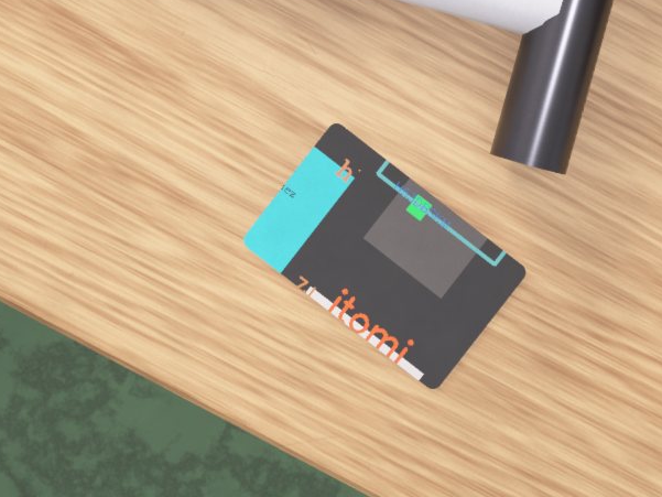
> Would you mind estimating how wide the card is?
5.3 cm
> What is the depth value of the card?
77.6 cm
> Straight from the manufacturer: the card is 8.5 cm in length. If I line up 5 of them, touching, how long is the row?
42.5 cm
